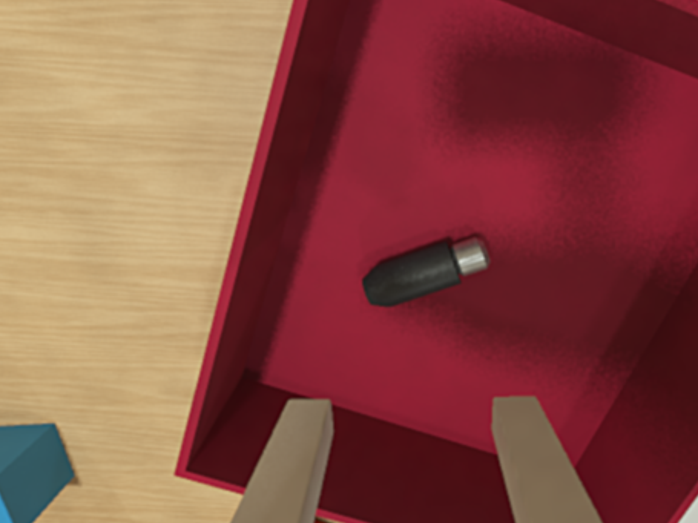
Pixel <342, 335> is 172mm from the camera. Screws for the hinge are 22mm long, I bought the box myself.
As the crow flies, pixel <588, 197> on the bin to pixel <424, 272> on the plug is 64mm.
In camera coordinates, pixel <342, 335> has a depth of 172mm.
